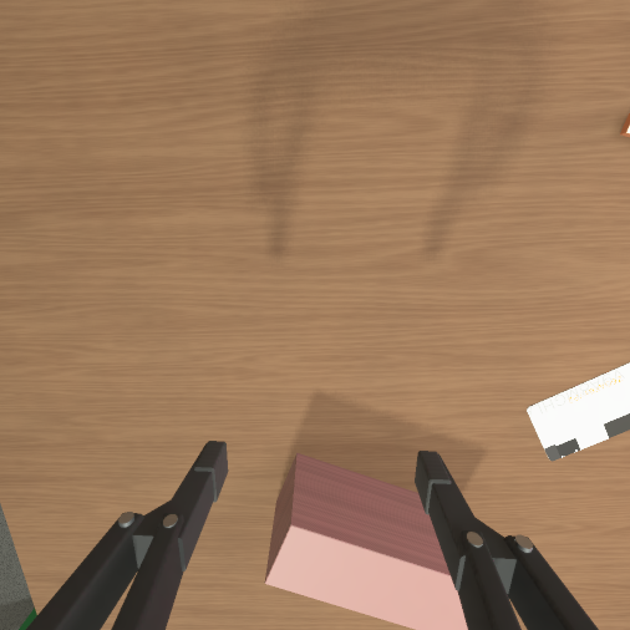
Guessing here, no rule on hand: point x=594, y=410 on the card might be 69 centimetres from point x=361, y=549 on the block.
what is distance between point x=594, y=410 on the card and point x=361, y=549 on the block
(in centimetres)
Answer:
Around 19.9cm
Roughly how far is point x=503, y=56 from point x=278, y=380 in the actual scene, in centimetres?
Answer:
Around 24.9cm
